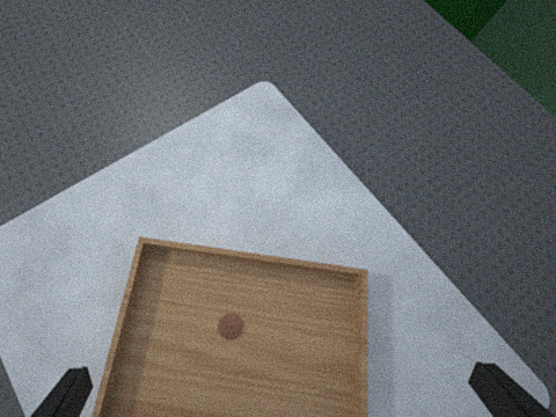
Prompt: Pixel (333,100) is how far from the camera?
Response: 416mm

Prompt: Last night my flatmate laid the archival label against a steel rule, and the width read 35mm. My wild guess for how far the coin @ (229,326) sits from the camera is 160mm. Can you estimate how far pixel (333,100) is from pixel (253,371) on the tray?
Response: 337mm

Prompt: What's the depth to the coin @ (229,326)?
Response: 296mm

